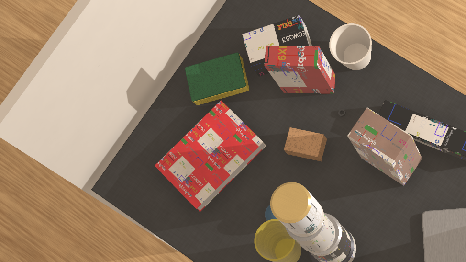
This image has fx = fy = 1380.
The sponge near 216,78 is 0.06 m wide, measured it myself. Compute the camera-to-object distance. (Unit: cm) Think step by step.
Real span = 6.0 cm, as given
Endpoints: (211, 60), (222, 97)
Span in pixels = √((222 − 211)² + (97 − 60)²) = 39 px
Depth = focal length × real span / span in pixels = 1380 × 6.0 / 39 = 212.3 cm
